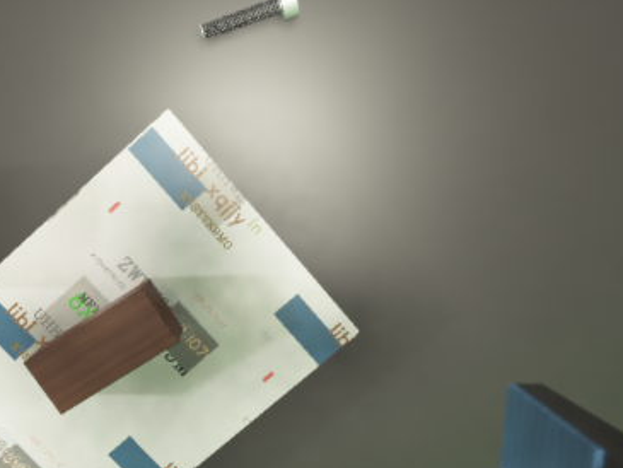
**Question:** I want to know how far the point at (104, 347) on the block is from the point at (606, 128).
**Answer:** around 0.273 meters

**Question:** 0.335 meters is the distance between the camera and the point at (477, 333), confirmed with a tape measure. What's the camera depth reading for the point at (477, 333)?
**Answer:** 0.335 meters

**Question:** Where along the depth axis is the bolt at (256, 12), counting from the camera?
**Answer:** around 0.293 meters

